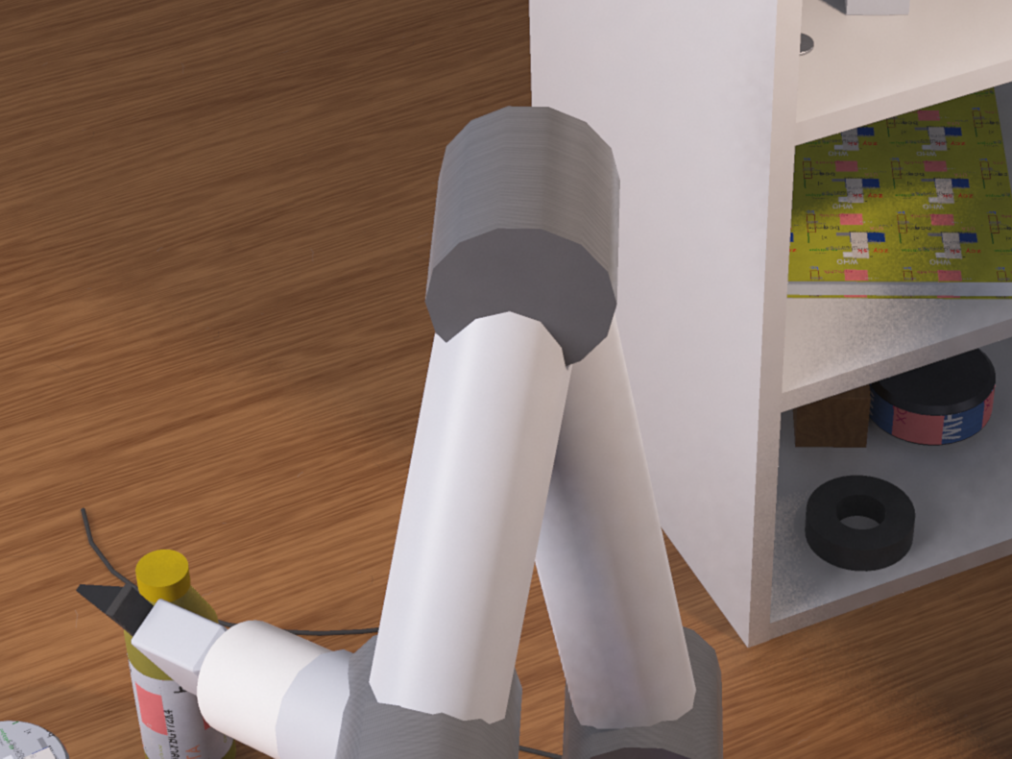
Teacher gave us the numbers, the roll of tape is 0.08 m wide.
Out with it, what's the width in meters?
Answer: 0.08 m
